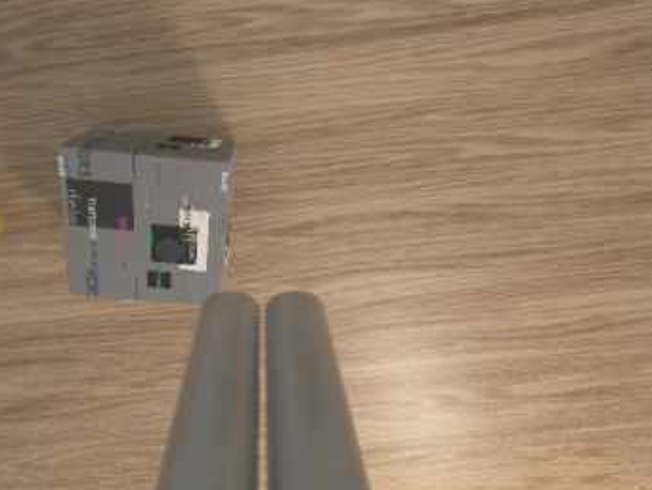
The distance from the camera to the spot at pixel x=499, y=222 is 39 cm.
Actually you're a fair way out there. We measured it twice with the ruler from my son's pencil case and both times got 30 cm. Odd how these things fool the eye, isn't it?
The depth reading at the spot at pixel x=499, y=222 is 30 cm.
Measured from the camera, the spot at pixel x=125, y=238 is 22 cm away.
